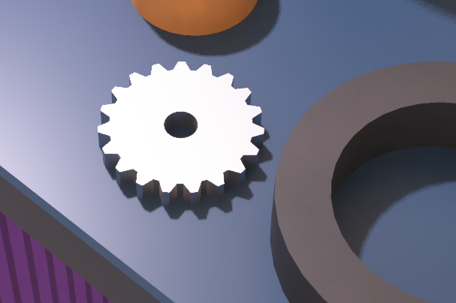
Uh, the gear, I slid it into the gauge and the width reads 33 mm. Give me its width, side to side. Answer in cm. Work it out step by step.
Actual size = 3.3 cm, as given
There's nothing to calculate: the width is 3.3 cm.
